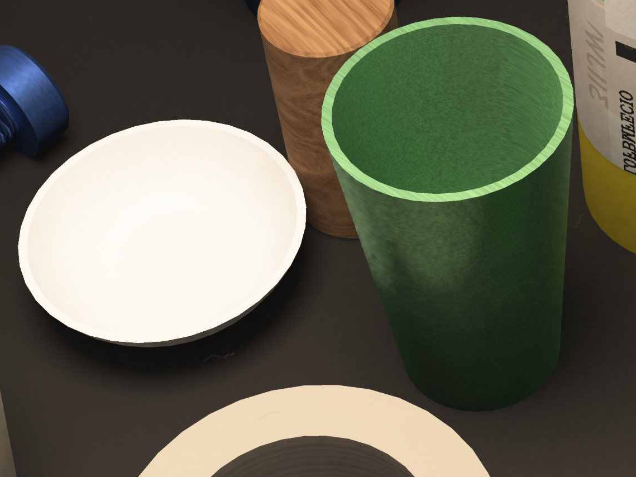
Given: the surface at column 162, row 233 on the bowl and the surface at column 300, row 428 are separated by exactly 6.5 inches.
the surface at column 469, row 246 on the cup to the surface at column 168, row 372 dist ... 6.7 inches
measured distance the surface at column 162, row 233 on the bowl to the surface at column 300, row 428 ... 6.5 inches
